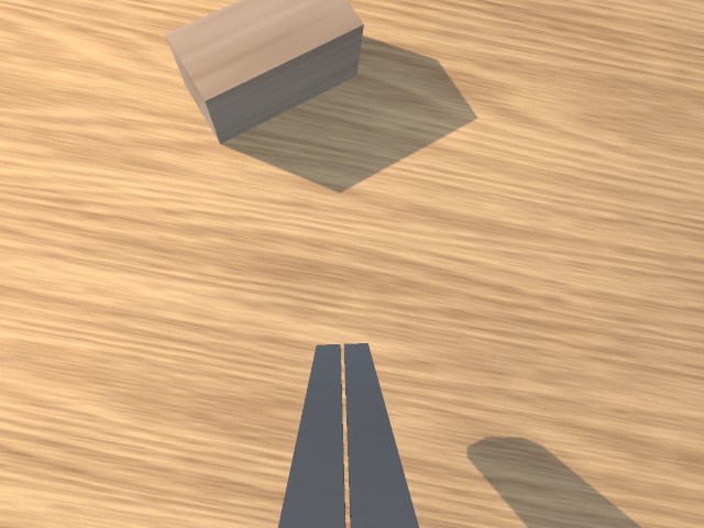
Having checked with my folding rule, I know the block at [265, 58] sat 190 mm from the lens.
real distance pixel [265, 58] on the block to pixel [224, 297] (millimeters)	85
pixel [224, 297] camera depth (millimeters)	201
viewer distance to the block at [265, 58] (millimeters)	190
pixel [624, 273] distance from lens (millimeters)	214
